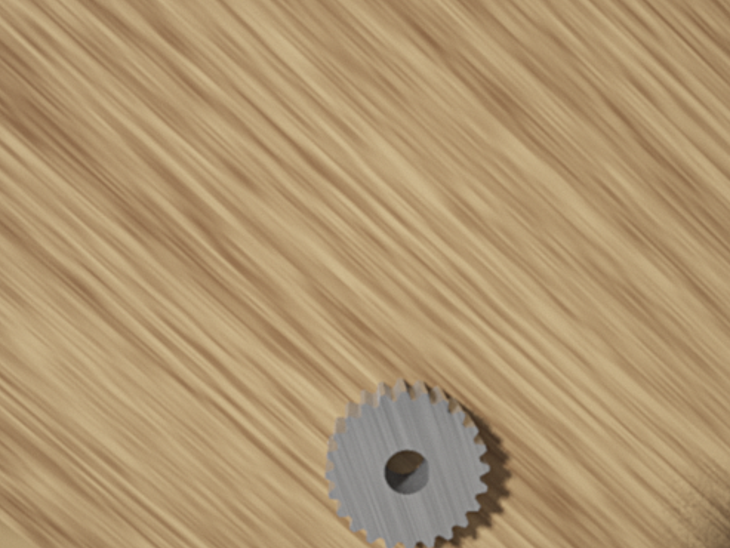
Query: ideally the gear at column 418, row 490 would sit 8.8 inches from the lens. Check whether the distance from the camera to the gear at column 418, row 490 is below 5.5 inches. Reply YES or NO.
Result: NO
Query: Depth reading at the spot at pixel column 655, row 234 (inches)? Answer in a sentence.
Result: It's 7.3 inches away.
